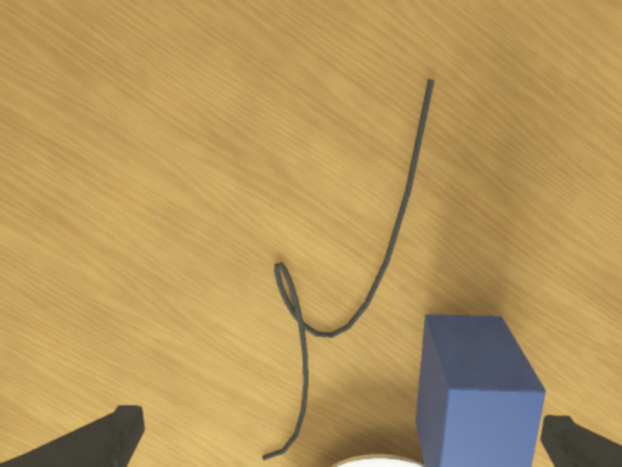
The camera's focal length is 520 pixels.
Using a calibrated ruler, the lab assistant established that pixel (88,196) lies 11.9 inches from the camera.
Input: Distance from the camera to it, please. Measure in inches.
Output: 11.9 inches.
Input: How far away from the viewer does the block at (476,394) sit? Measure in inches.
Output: 9.9 inches.
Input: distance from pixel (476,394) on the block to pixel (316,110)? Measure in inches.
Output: 6.5 inches.
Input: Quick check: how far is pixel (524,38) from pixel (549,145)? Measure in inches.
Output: 2.3 inches.
